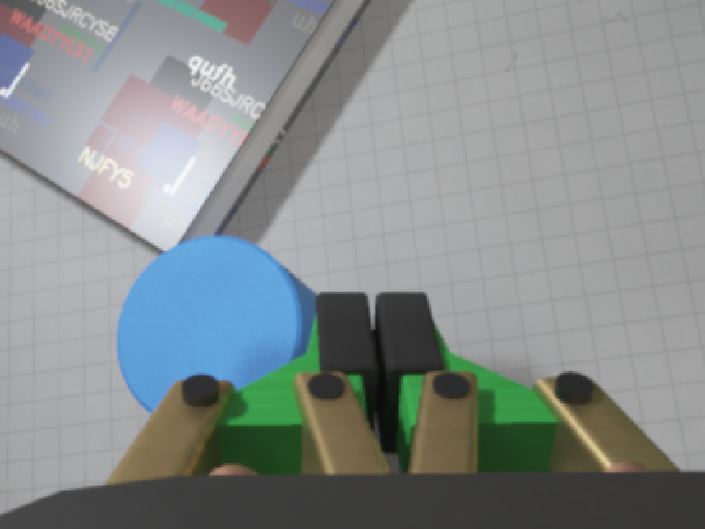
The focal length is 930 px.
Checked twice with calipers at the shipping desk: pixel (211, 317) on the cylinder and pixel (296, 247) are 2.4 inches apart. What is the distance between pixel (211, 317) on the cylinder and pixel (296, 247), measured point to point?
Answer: 2.4 inches
